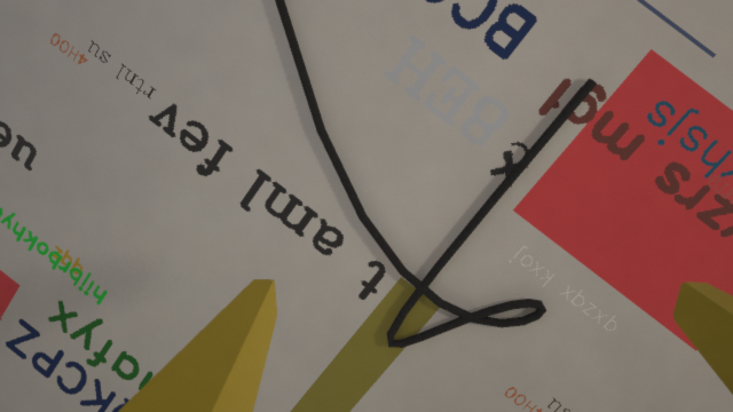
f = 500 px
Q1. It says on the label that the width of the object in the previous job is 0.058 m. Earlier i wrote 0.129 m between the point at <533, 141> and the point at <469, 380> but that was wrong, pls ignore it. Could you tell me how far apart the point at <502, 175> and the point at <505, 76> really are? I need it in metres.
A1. Approximately 0.044 m.

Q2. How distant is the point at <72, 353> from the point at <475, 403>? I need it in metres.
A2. Approximately 0.221 m.

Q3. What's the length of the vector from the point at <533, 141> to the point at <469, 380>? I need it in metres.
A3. Approximately 0.119 m.

